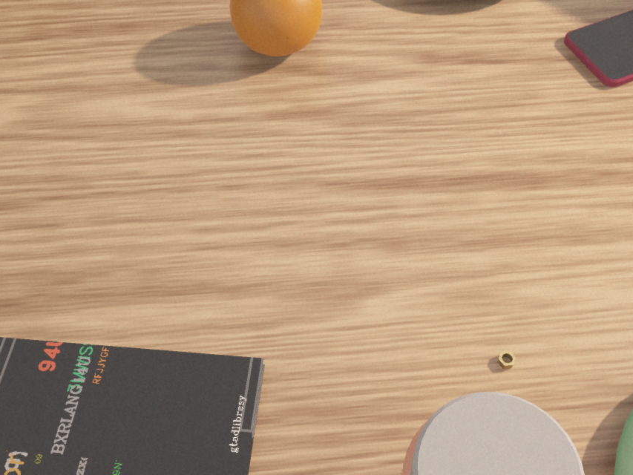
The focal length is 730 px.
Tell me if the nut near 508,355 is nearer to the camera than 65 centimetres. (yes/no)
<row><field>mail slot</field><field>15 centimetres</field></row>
yes
